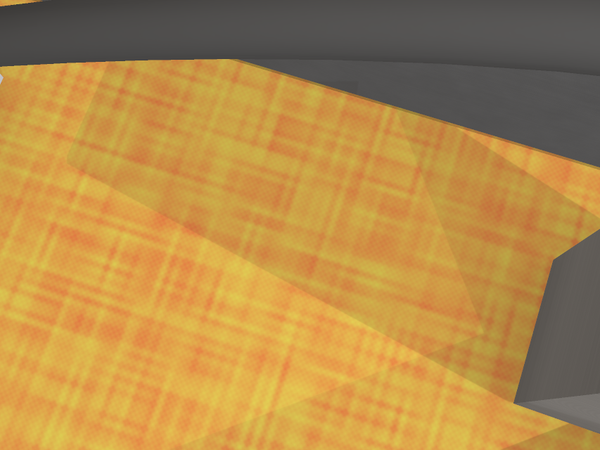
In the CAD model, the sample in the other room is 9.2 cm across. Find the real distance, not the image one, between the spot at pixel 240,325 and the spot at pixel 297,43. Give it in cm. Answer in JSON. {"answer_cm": 18.4}
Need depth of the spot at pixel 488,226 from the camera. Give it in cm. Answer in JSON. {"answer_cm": 31.8}
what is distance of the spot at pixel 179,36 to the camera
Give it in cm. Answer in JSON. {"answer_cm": 15}
